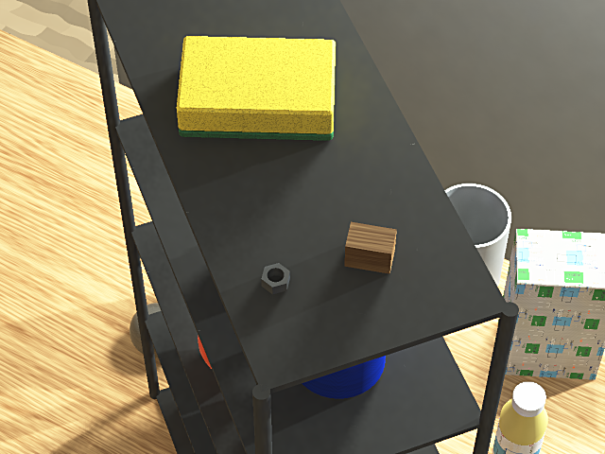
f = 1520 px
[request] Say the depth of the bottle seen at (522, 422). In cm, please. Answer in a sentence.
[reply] The camera sees the bottle seen at (522, 422) at a depth of 141.4 centimeters.
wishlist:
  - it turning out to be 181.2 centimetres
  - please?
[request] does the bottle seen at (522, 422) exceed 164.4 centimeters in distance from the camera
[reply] No
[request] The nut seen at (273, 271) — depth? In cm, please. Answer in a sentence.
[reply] The depth of the nut seen at (273, 271) is 94.4 centimeters.
